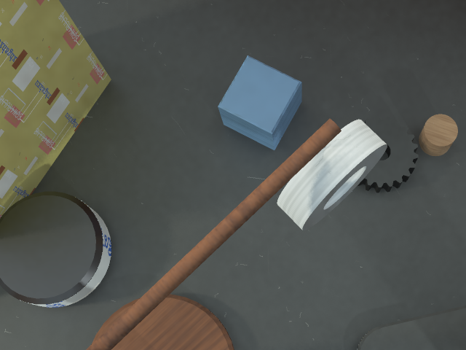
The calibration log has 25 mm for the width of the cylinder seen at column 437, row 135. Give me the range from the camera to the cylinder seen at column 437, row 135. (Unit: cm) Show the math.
Real size = 2.5 cm (as stated)
Edges: (423, 127), (452, 142)
Size in pixels = sqrt((452 - 423)^2 + (142 - 127)^2) = 33 px
Focal length ≈ 760 px
Depth = focal length * real size / size in pixels = 760 * 2.5 / 33 = 57.6 cm
